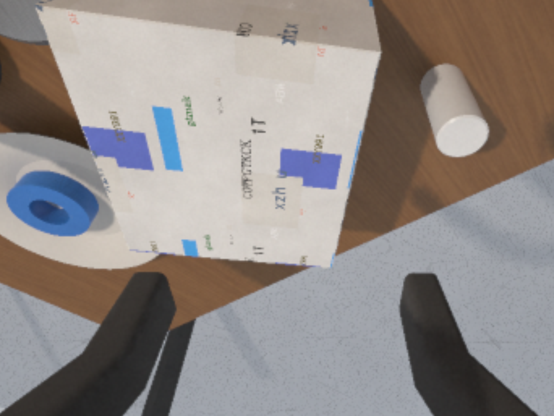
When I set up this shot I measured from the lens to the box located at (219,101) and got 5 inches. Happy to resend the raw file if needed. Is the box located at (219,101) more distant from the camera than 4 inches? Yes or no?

Yes

